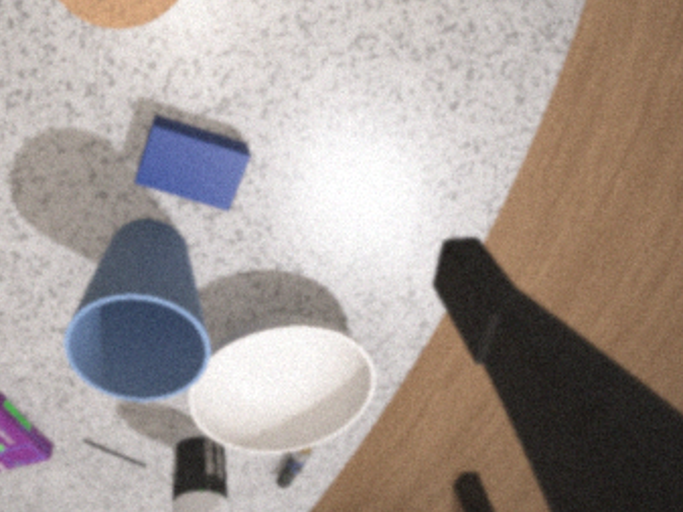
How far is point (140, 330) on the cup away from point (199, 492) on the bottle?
About 177 mm apart.
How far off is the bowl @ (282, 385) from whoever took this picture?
515 mm, roughly.
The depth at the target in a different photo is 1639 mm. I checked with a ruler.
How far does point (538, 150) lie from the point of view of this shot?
The depth is 1201 mm.
